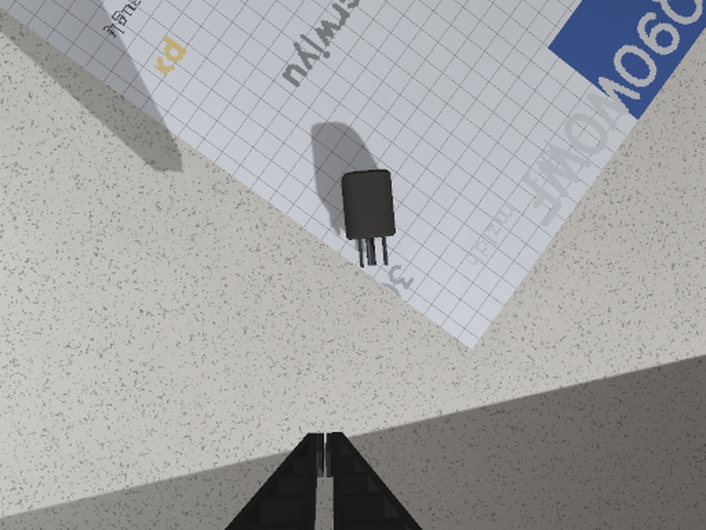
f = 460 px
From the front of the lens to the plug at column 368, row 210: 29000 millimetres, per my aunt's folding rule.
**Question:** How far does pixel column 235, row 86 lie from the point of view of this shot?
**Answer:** 255 millimetres

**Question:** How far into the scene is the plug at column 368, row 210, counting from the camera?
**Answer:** That 29000 millimetres doesn't fit this picture. I'd estimate 233 millimetres.

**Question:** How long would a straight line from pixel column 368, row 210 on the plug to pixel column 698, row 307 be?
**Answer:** 211 millimetres

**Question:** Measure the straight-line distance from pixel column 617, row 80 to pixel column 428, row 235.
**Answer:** 141 millimetres

